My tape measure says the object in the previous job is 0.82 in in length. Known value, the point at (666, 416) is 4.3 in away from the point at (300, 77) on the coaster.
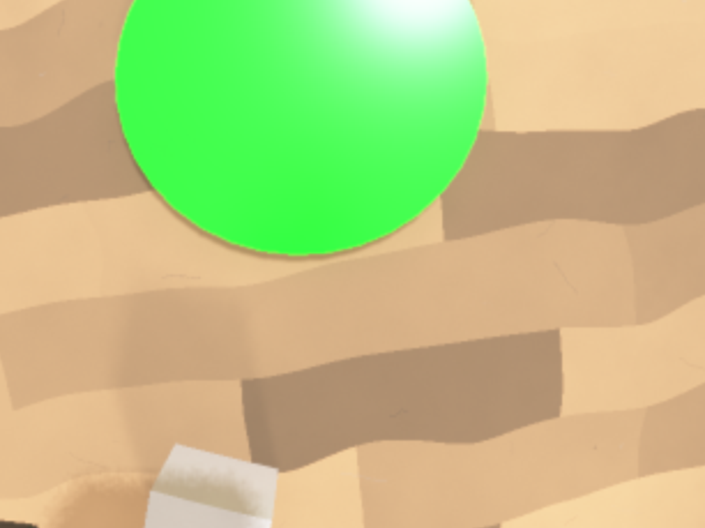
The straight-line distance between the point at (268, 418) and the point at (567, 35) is 4 in.
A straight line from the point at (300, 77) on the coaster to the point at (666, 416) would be 4.3 in long.
